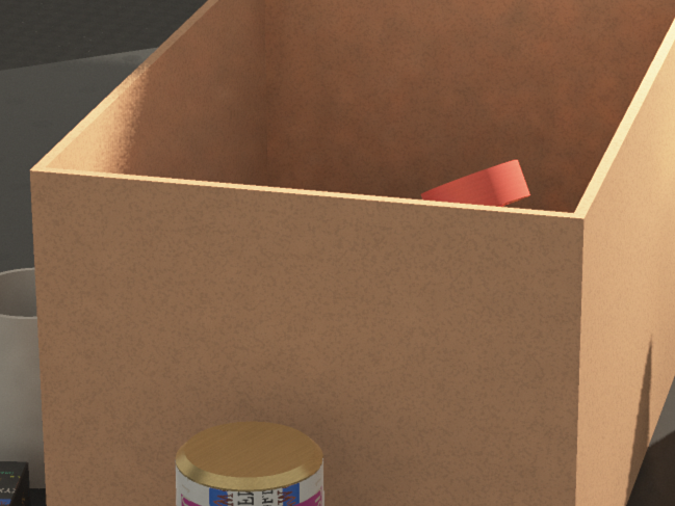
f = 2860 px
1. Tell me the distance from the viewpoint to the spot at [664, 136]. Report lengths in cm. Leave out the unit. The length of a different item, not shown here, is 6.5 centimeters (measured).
150
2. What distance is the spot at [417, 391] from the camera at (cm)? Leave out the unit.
132
